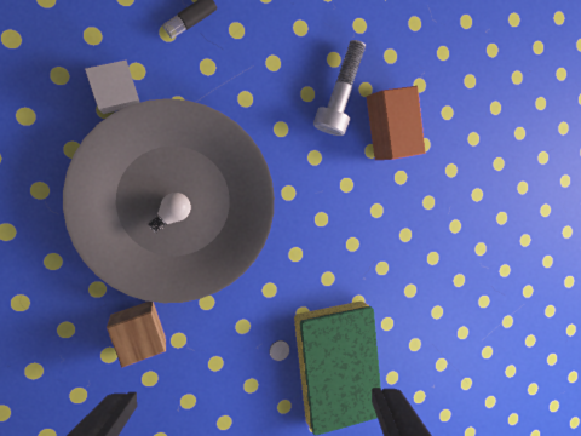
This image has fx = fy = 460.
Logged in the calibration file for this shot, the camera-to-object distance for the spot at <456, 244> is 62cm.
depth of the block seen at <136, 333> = 47.1cm.
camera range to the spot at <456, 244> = 62cm.
